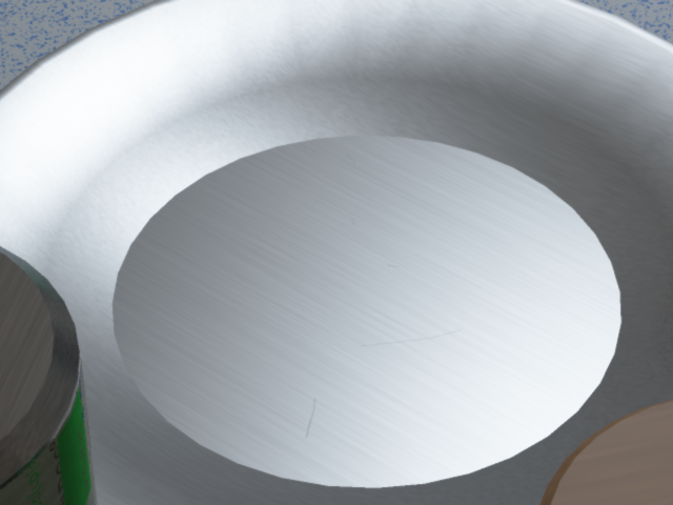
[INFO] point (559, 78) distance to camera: 597 mm.
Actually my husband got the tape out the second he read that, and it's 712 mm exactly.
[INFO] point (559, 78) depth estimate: 712 mm.
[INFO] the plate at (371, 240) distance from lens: 679 mm.
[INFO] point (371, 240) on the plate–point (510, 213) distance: 42 mm.
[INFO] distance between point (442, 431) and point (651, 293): 78 mm.
